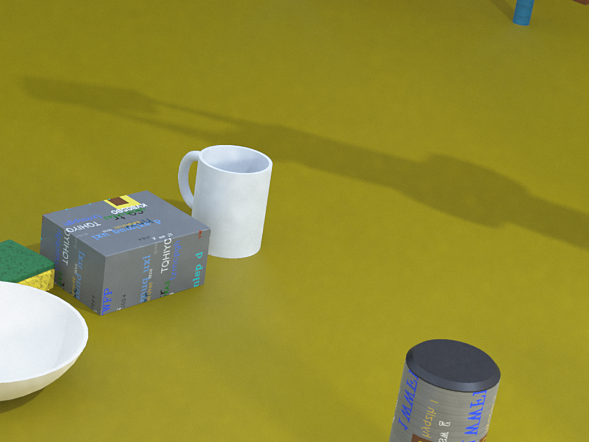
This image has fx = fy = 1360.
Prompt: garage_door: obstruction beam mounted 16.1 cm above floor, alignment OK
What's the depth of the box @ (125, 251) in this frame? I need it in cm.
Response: The depth is 115.9 cm.

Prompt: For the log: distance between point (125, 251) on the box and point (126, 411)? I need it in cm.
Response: Just about 16.9 cm.

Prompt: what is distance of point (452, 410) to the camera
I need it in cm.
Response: That's 91.2 cm.

